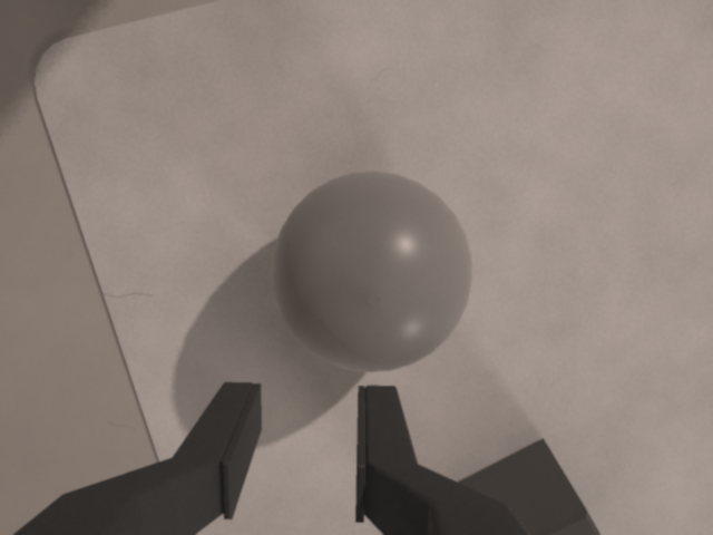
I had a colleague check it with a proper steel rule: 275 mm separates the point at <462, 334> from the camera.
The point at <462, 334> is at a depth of 275 mm.
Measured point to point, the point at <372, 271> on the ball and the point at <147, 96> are 132 mm apart.
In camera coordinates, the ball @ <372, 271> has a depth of 191 mm.
